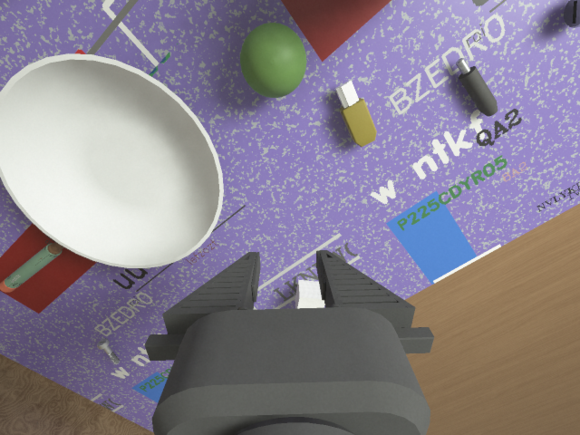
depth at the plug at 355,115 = 8.3 in.
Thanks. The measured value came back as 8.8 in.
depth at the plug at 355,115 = 8.8 in.
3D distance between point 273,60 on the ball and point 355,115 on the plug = 3.1 in.
